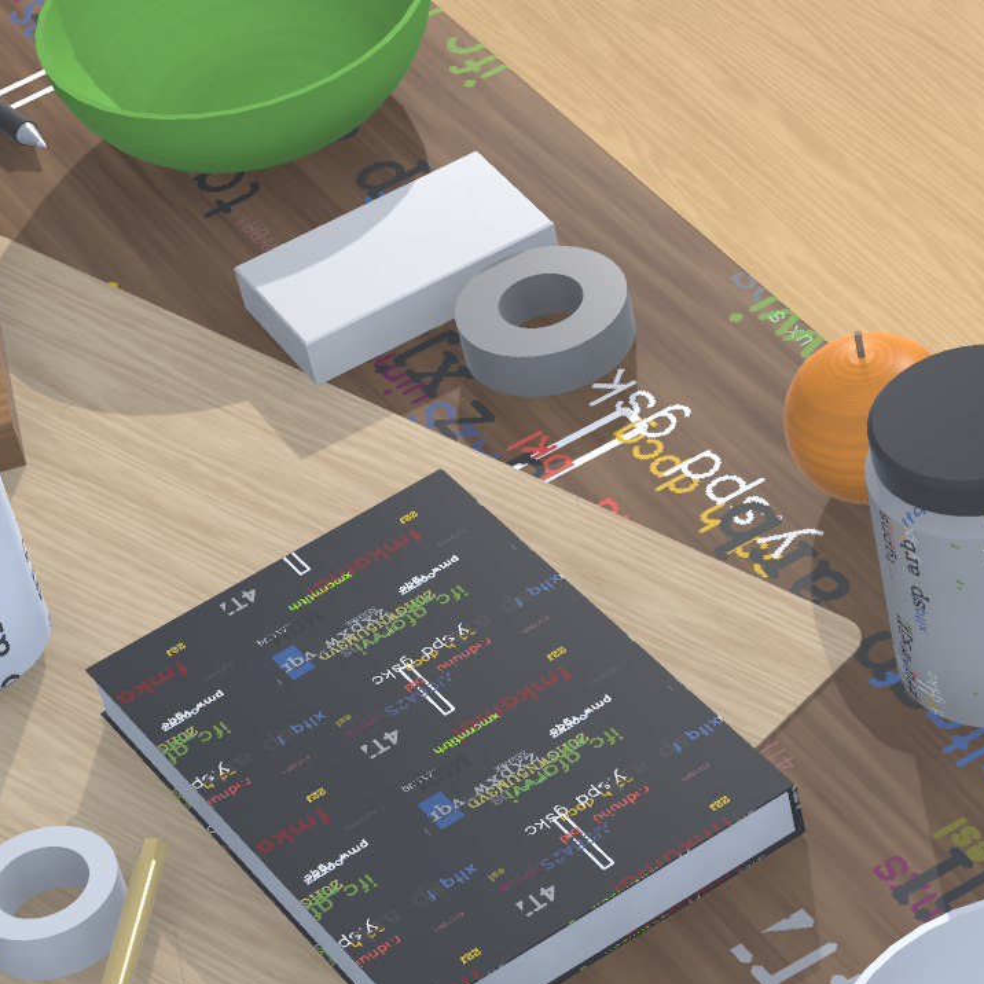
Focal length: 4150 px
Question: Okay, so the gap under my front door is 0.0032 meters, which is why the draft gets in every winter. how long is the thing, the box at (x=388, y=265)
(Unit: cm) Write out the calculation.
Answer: Distance from the camera: about 155.9 cm
Opposite edges: (267, 330), (530, 201)
Span in pixels = sqrt((530 - 267)^2 + (330 - 201)^2) = 293 px
Physical span = distance from the camera * span in pixels / focal length = 155.9 * 293 / 4150 = 11.0 cm
